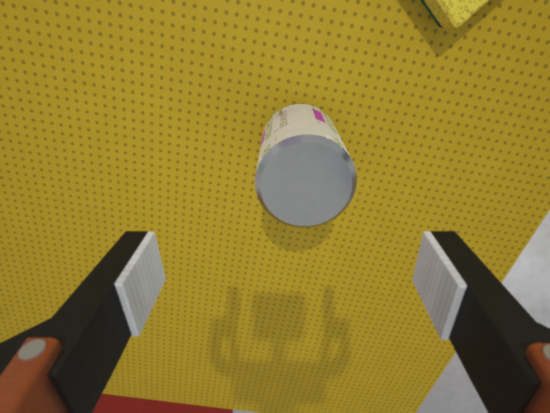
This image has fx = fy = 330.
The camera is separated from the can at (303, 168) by 9.1 inches.
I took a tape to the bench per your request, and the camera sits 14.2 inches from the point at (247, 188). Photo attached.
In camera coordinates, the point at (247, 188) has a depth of 14.2 inches.
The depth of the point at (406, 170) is 13.7 inches.
